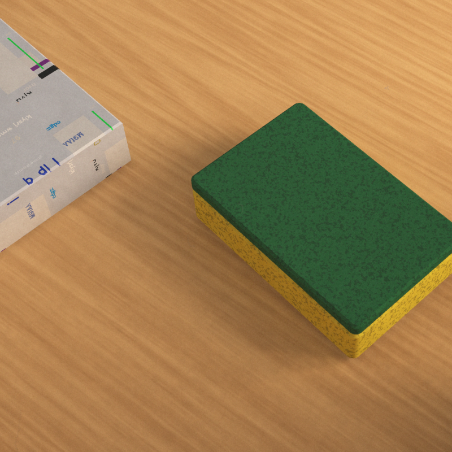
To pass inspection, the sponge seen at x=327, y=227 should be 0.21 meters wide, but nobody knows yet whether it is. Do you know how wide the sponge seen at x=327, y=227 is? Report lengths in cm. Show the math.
Depth ≈ 35.2 cm
Opposite edges: (268, 282), (378, 164)
Span in the image = √((378 - 268)² + (282 - 164)²) = 161 px
Focal length ≈ 930 px
Actual span = depth · span in the image / focal length = 35.2 · 161 / 930 = 6.1 cm
